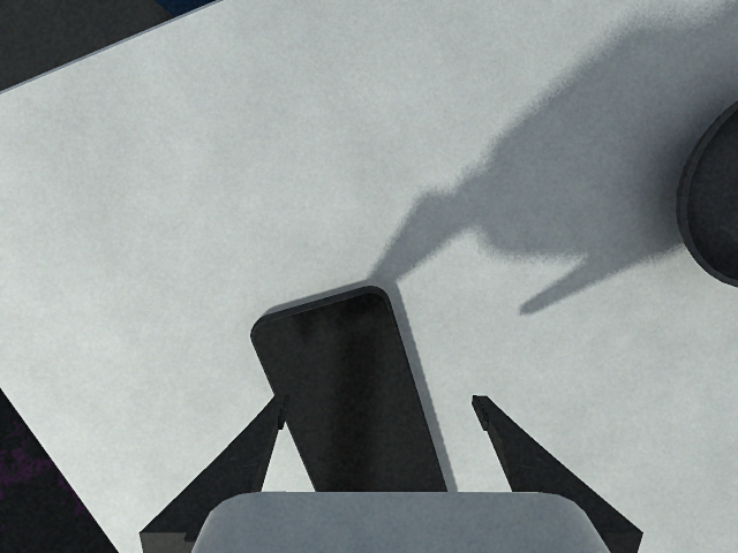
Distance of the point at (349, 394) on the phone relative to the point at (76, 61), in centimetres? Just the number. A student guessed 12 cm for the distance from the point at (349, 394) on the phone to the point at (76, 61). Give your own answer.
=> 20
